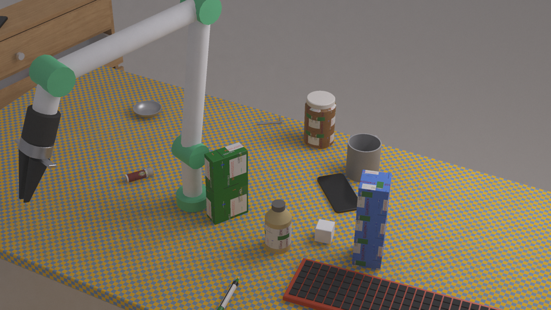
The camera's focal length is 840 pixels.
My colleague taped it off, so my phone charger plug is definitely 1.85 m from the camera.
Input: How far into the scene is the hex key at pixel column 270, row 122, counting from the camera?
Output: 2.32 m
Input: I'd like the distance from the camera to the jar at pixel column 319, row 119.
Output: 2.17 m
